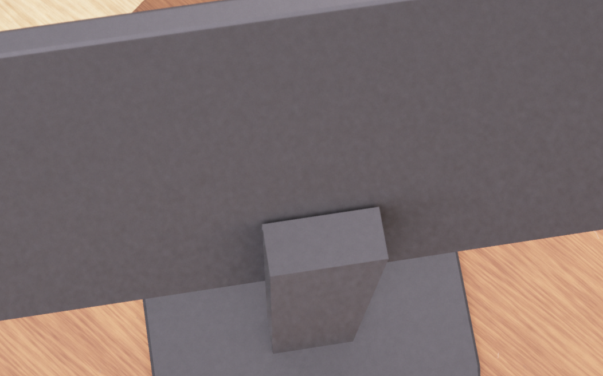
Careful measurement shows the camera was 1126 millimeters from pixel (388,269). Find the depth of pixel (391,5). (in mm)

Approx. 458 millimeters.

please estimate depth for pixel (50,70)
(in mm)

Approx. 465 millimeters.

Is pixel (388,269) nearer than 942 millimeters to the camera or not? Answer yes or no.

No.

